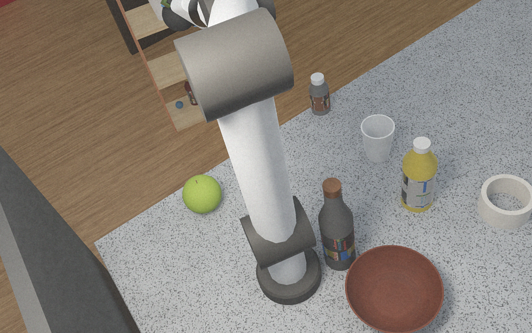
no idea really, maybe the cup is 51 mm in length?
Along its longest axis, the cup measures 102 mm.
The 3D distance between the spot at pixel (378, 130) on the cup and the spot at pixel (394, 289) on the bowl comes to 354 mm.
